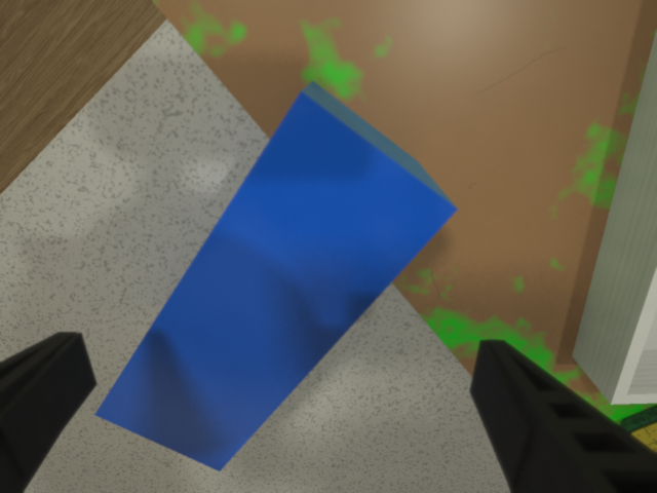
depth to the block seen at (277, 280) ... 10 cm
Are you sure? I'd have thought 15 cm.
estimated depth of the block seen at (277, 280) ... 10 cm
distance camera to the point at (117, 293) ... 16 cm
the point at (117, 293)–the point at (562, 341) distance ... 19 cm
